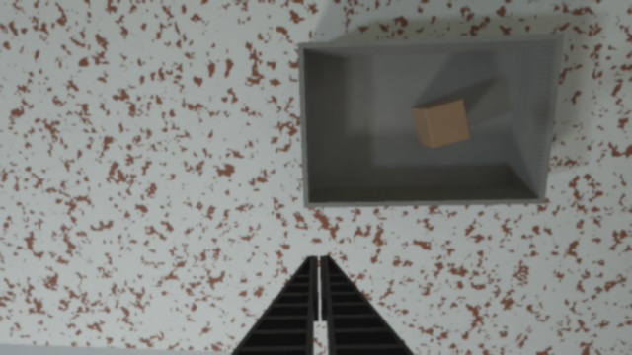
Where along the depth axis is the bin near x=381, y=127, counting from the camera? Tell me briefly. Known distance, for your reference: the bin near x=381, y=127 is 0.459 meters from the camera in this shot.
0.459 meters from the camera.
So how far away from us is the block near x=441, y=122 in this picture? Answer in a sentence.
The camera is 0.389 meters from the block near x=441, y=122.
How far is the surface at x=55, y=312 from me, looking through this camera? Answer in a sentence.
That's 0.543 meters.
